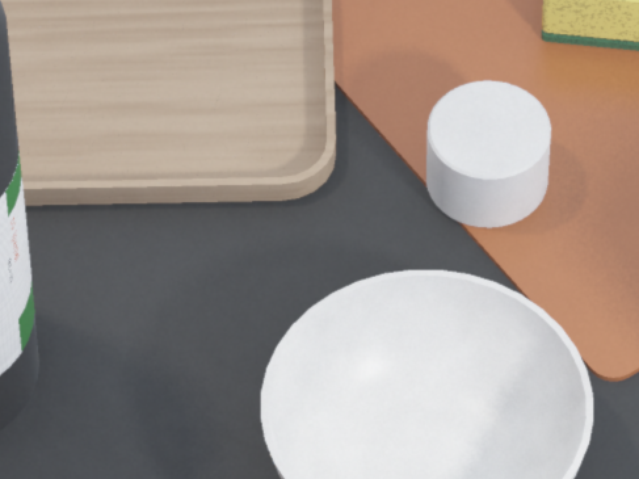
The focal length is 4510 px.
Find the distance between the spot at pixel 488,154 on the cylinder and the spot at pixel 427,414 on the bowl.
0.12 m
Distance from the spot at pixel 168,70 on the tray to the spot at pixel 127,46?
0.02 m
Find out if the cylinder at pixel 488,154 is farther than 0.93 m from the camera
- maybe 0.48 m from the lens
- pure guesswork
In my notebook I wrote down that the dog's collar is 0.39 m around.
Yes
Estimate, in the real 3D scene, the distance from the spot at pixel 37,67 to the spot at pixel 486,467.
0.29 m
